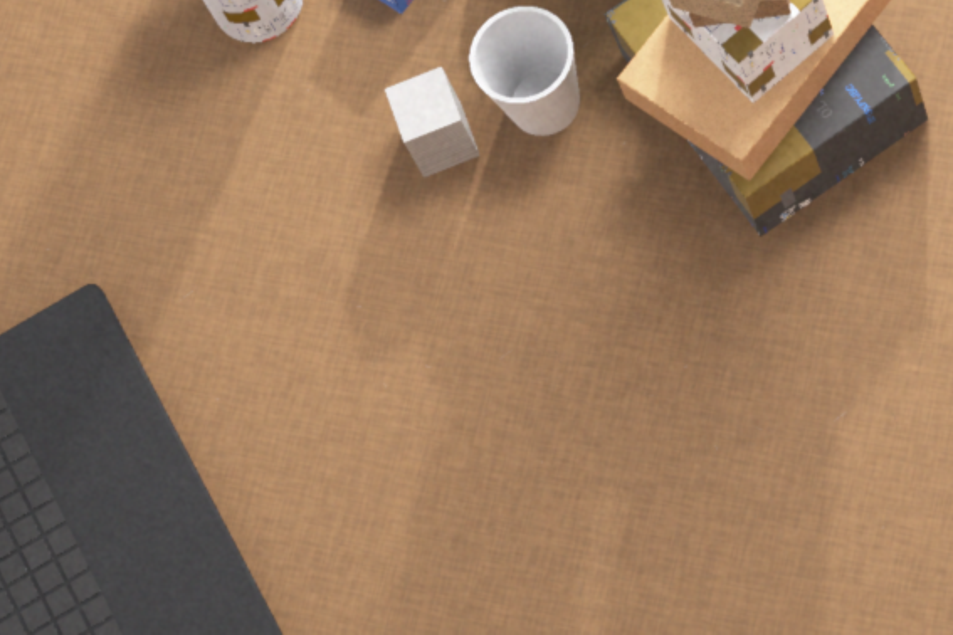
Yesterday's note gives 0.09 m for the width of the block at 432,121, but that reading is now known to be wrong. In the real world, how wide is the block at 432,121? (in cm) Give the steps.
Depth: about 294.5 cm
Opposite edges: (402, 134), (463, 109)
Apparent size = sqrt((463 - 402)^2 + (134 - 109)^2) = 66 px
Focal length: about 4350 px
Physical size = depth * apparent size / focal length = 294.5 * 66 / 4350 = 4.5 cm
